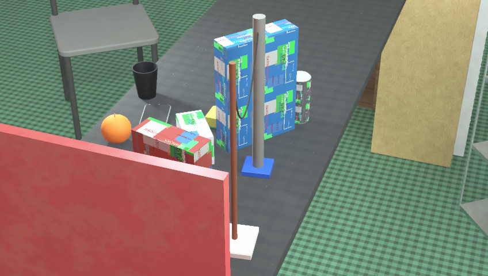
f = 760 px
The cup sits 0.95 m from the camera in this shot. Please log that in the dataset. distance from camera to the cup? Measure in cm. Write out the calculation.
Depth = 95.0 cm, as given
Answer: 95.0 cm
